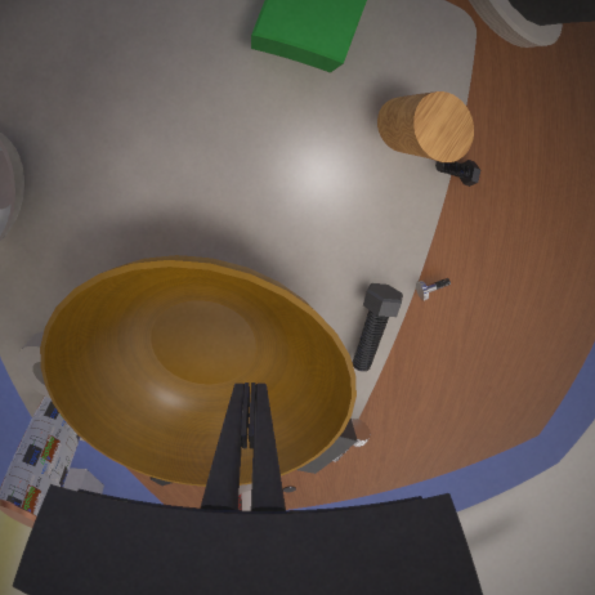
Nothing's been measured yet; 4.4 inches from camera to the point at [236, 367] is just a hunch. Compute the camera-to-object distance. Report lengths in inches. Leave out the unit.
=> 9.2
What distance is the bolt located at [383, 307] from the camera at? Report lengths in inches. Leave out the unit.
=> 7.8
